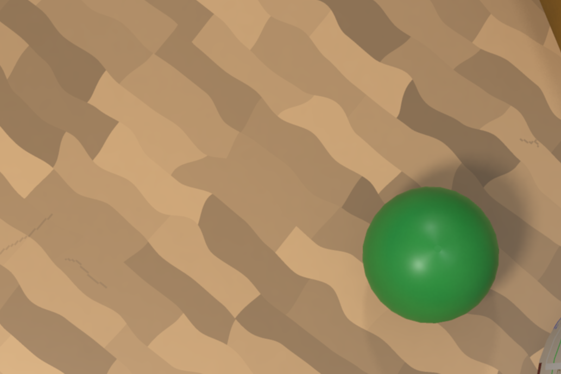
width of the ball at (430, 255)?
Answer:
Looks like 0.039 metres.
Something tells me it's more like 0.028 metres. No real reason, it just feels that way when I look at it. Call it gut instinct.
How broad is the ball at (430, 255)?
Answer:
I'd estimate 0.039 metres.
